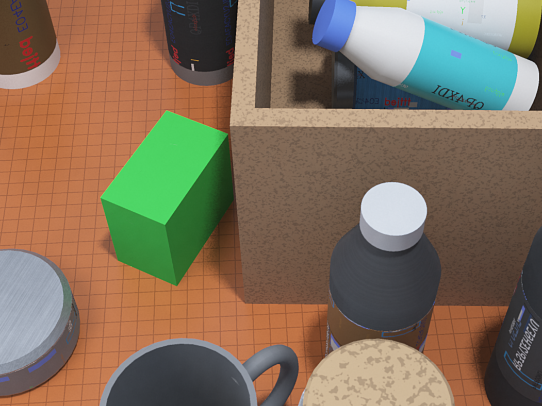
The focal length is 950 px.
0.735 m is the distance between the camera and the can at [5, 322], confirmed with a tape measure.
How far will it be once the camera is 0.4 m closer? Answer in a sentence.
It works out to 0.335 m.
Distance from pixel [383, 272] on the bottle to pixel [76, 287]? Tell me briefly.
0.317 m
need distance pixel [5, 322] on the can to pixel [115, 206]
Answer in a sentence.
I get 0.121 m.
